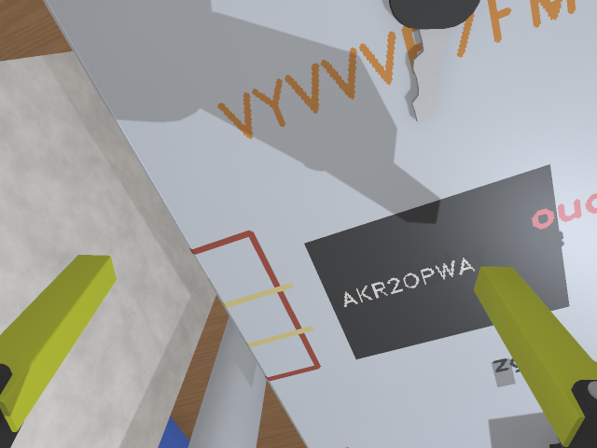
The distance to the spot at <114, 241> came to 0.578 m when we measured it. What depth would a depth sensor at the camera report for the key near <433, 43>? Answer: 0.095 m
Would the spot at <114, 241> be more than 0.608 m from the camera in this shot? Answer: no
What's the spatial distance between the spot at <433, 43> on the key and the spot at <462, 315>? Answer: 0.084 m
